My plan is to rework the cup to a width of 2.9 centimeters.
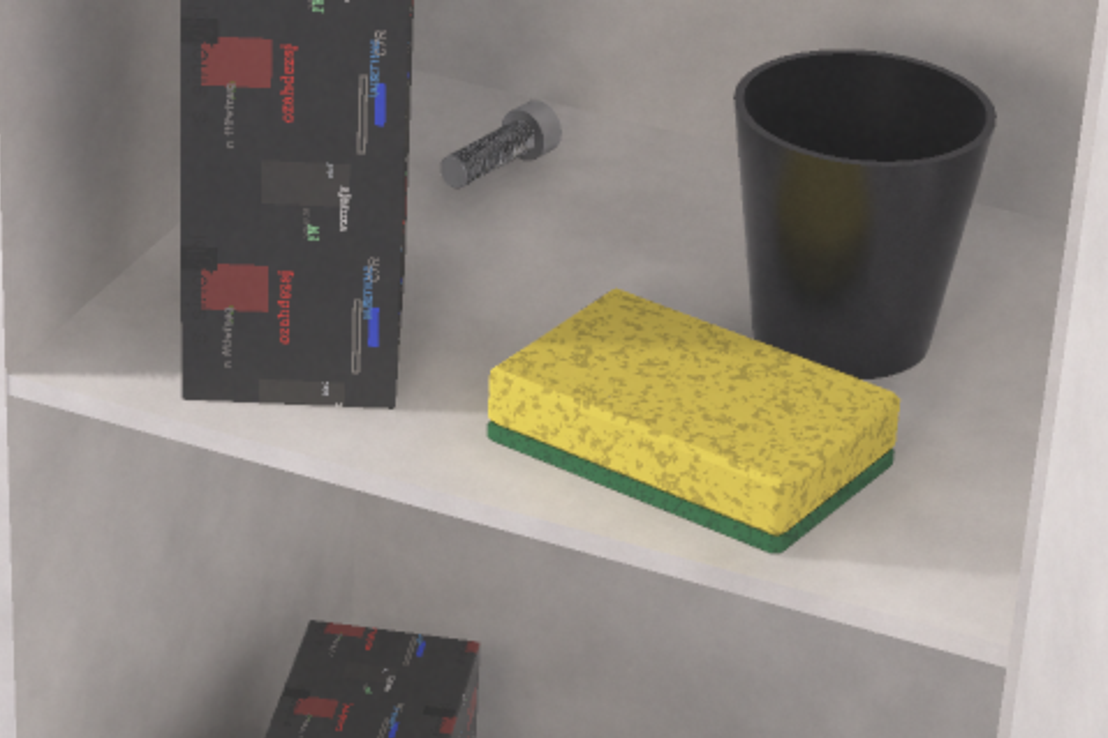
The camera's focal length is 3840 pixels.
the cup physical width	7 centimeters
